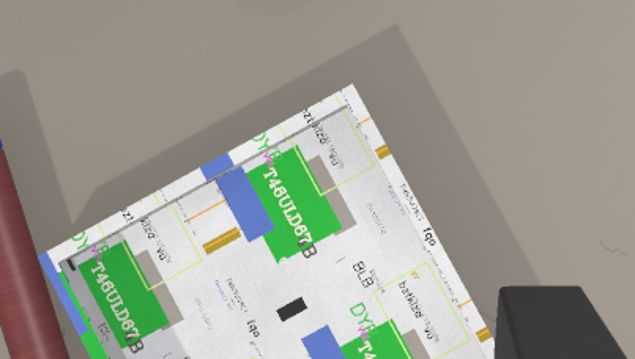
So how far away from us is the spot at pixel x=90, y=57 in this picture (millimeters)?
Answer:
341 mm
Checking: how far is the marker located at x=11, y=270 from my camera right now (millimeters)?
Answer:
326 mm
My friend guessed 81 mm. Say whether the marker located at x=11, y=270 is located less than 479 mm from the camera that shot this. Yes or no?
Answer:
Yes
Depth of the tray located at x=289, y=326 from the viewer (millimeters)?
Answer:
335 mm
